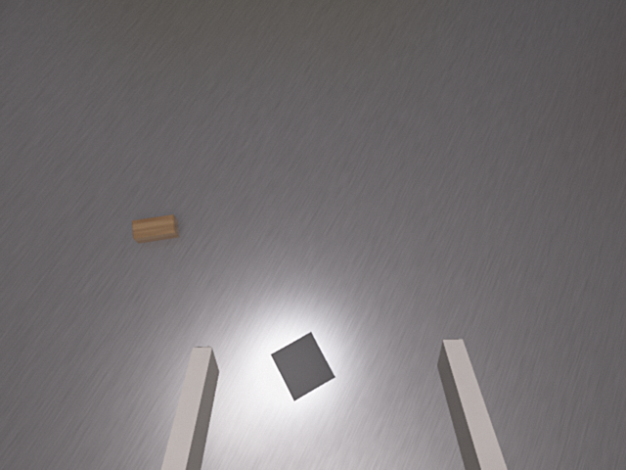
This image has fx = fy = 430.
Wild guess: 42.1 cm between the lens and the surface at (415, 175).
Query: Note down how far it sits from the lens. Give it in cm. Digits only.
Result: 41.7
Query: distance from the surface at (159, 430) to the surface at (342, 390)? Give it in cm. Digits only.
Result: 14.9
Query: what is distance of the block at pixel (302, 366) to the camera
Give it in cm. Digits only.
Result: 32.9
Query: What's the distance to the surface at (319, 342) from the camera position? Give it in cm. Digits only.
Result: 36.5
